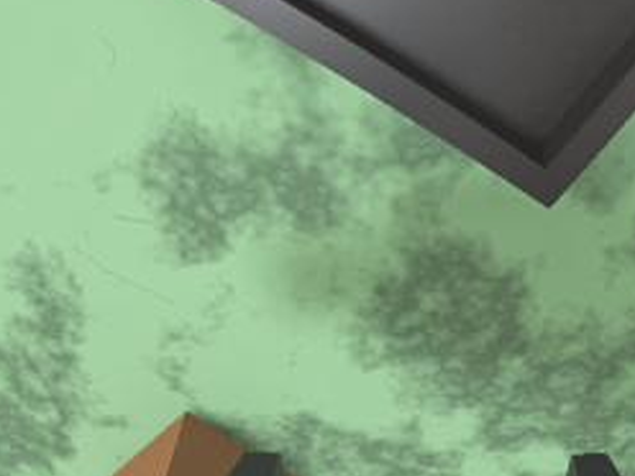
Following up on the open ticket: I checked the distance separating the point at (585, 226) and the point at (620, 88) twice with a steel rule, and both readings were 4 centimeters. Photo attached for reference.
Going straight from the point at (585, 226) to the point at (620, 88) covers 4 centimeters.
